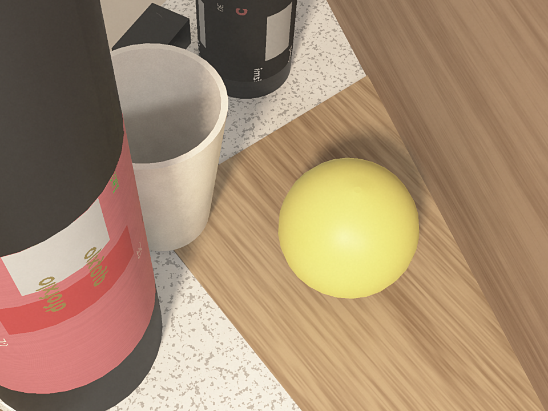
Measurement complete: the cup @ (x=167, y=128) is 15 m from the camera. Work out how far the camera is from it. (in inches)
I think there's been a mix-up: it looks like 15 inches, not 15 m.
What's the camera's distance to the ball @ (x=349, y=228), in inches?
approx. 13 inches
